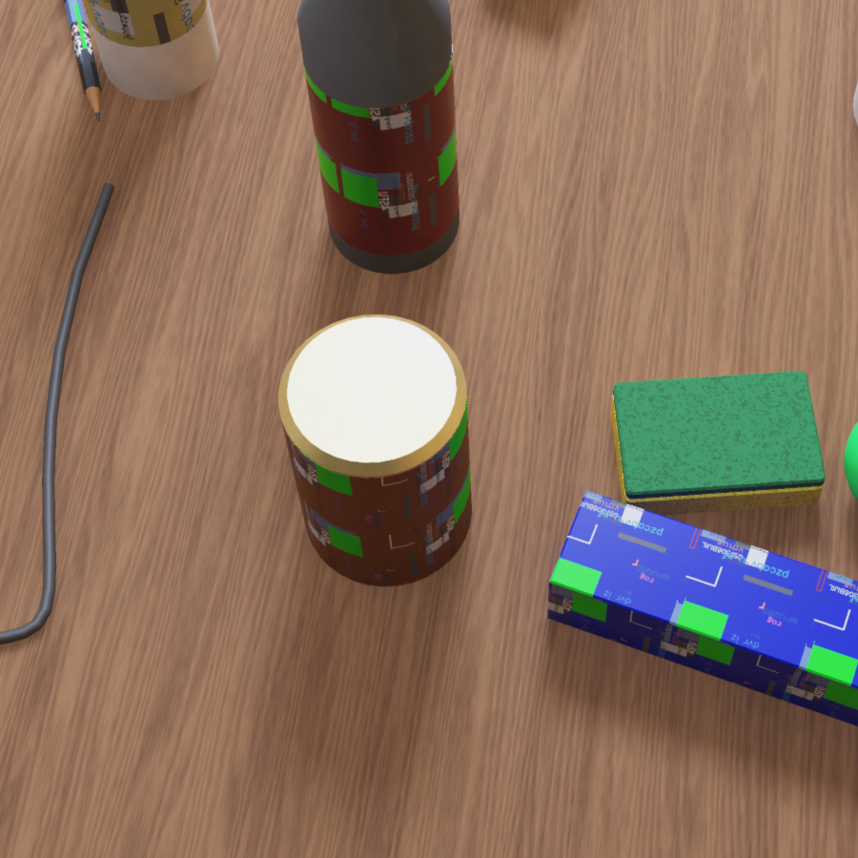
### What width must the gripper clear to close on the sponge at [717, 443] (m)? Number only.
0.061

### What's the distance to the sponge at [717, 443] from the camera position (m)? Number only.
0.775

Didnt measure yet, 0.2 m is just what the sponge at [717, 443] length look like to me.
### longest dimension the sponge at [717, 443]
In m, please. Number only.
0.089

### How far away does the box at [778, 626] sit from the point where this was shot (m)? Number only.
0.717

